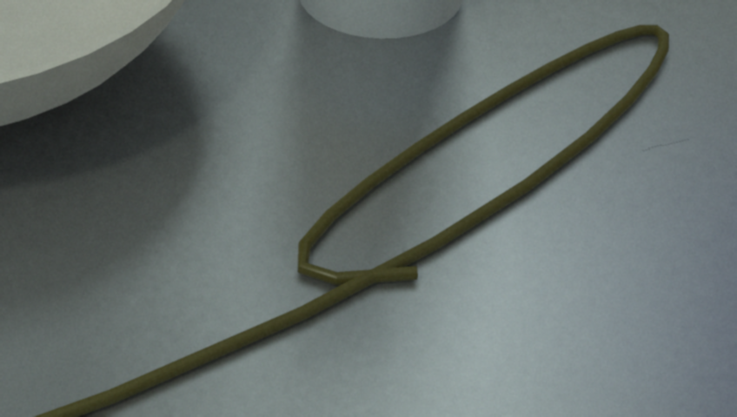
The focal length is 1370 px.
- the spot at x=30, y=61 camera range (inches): 17.8
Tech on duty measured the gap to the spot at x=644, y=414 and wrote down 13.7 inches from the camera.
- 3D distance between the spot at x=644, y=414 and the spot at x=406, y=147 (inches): 4.8
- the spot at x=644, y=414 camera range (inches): 13.7
